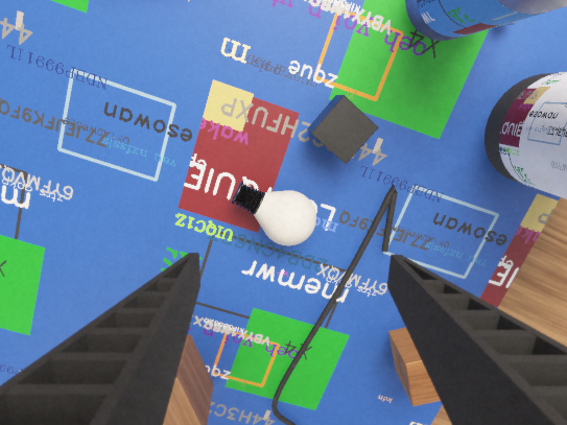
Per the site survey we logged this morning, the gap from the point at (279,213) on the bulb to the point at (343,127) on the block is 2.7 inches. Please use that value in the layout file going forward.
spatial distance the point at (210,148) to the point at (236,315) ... 5.4 inches
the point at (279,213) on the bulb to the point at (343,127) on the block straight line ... 2.7 inches
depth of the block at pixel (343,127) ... 10.2 inches
